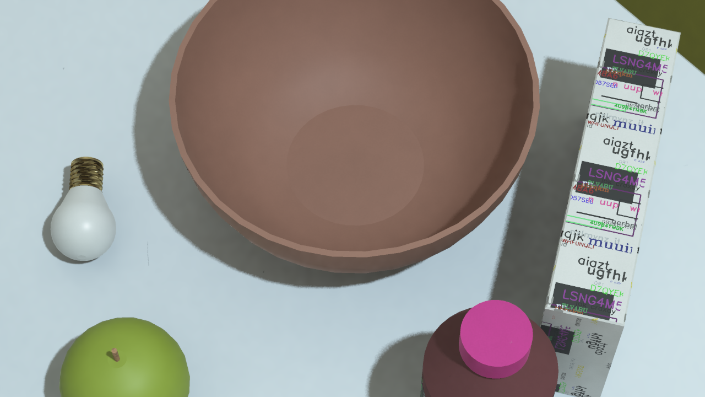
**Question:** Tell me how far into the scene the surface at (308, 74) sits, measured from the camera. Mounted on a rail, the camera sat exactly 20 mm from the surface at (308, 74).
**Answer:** It looks closer to 880 mm, so I'd double-check that 20 mm.

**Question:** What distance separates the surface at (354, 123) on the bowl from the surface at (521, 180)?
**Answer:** 92 mm

